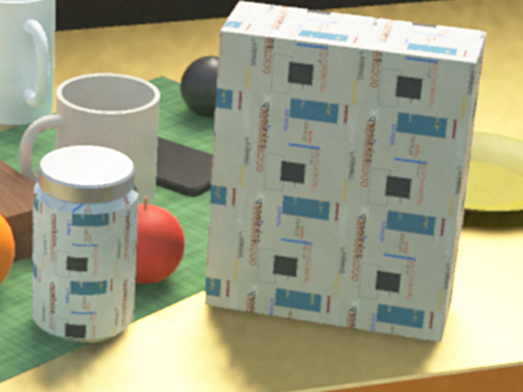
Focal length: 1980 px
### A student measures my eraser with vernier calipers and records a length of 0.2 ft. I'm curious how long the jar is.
0.4 ft

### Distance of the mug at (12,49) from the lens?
5.5 ft

